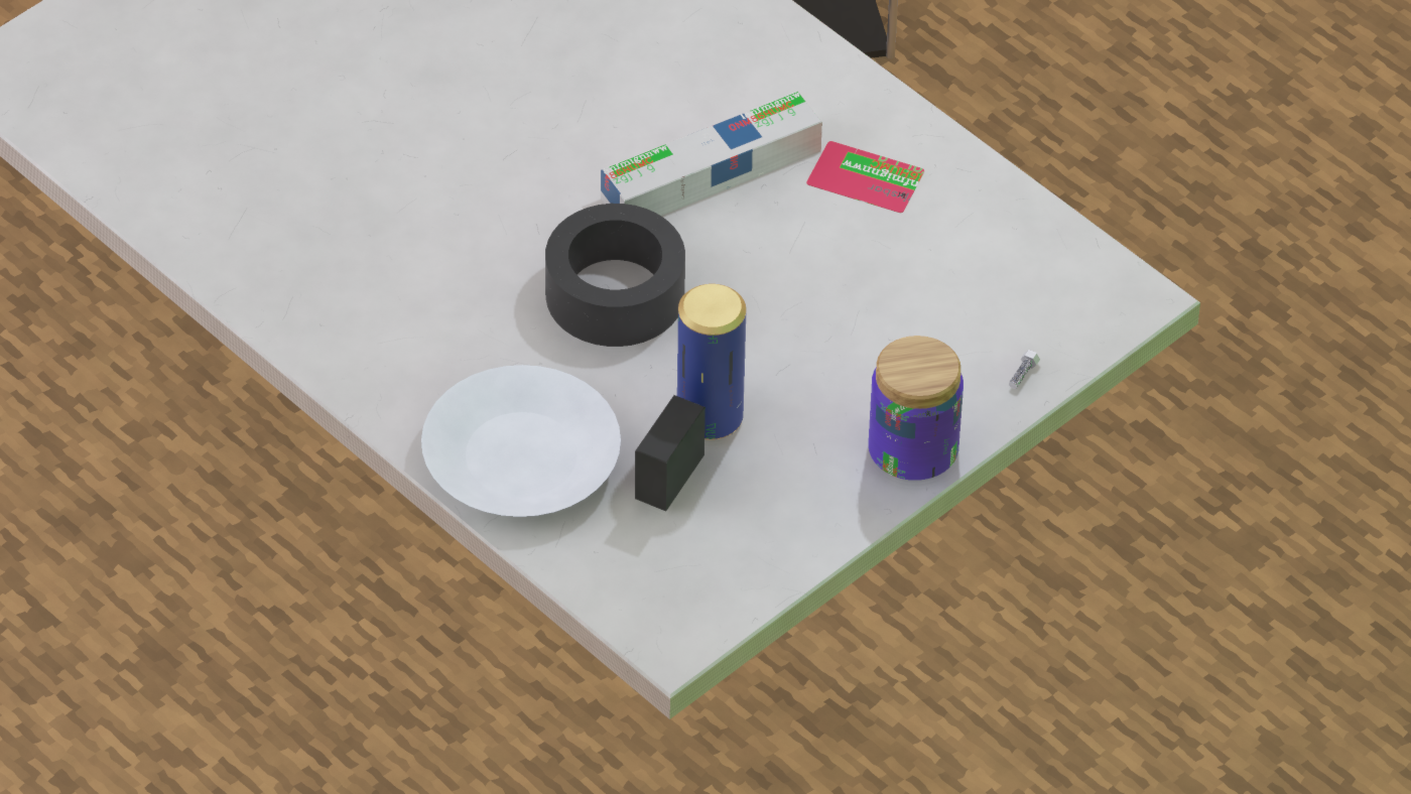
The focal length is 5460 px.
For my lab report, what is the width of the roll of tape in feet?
Width-wise, the roll of tape comes in at 0.4ft.
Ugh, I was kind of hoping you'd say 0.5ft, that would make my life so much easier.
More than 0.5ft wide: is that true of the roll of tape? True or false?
false
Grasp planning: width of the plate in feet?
Width-wise, the plate comes in at 0.5ft.
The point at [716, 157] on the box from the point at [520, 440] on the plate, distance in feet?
The point at [716, 157] on the box and the point at [520, 440] on the plate are 1.1ft apart.
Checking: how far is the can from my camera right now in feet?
The can sits 14ft from the camera.
